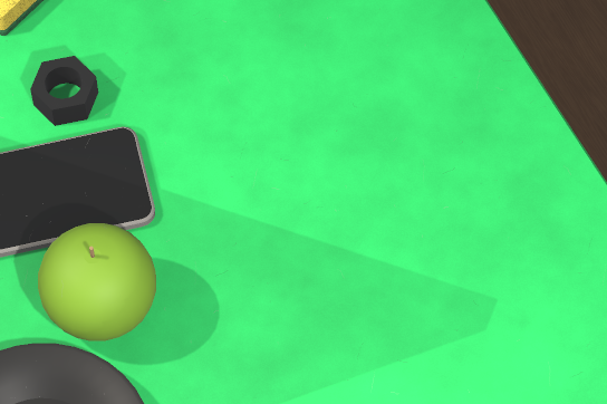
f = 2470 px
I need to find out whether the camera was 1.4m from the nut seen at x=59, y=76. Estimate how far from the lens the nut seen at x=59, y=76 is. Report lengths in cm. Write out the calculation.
Actual size ≈ 4.3 cm
Edges: (31, 97), (96, 84)
Size in the image = √((96 - 31)² + (97 - 84)²) = 66 px
Depth = focal length × actual size / size in the image = 2470 × 4.3 / 66 = 160.9 cm
